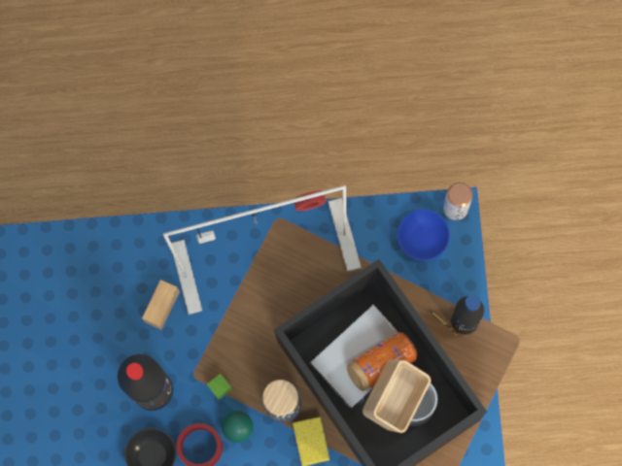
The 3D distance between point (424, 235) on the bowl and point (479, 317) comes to 0.9 ft.
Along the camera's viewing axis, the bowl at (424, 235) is 11.8 ft out.
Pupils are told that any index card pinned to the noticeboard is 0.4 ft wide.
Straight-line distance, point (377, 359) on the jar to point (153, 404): 1.5 ft.
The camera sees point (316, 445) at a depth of 11.4 ft.
